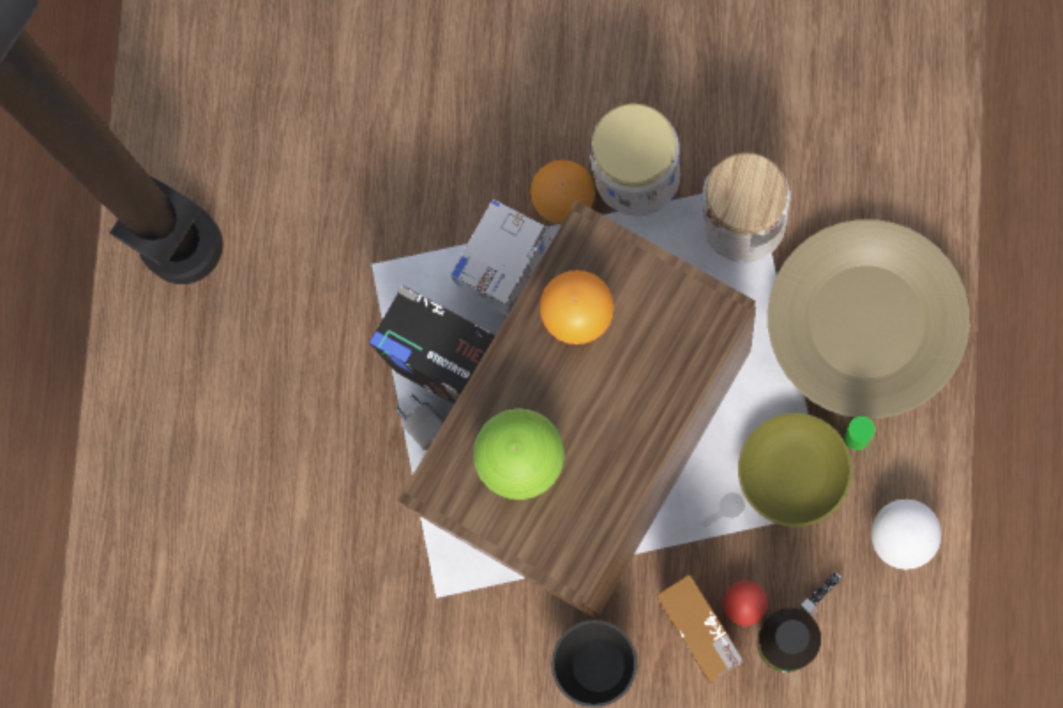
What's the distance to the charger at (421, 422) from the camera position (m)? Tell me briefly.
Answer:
Close to 2.11 m.
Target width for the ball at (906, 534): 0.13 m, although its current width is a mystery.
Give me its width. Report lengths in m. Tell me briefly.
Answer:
0.07 m
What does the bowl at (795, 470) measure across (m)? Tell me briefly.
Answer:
Approximately 0.11 m.
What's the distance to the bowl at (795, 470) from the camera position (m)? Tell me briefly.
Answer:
2.12 m or so.
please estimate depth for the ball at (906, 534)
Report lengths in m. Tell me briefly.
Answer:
Approximately 2.05 m.
